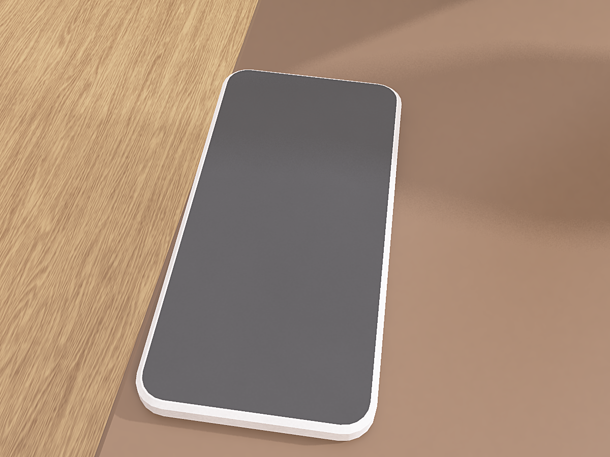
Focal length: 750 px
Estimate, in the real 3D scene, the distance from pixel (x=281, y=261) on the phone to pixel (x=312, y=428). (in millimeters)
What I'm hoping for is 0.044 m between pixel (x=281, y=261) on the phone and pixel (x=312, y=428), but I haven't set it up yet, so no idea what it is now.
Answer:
approximately 56 mm
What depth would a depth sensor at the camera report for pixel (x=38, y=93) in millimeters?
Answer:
approximately 1613 mm
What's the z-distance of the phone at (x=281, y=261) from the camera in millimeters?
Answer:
approximately 240 mm
